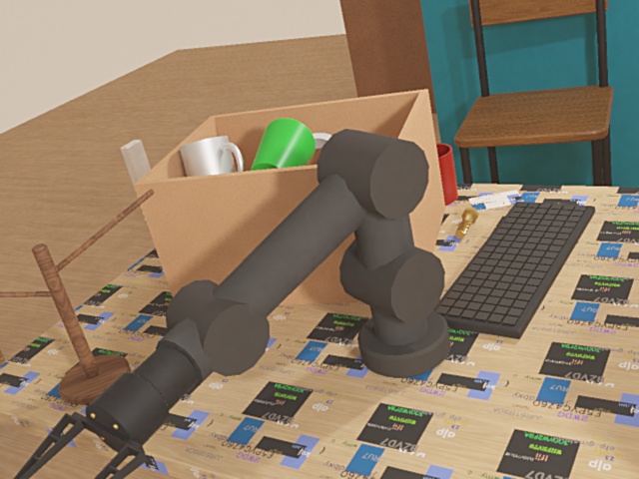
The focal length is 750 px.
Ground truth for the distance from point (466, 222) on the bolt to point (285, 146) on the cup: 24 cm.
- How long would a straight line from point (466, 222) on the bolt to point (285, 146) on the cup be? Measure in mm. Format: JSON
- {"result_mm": 240}
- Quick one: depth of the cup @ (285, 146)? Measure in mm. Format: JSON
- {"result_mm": 826}
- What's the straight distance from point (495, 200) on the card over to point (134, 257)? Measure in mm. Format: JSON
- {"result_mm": 1532}
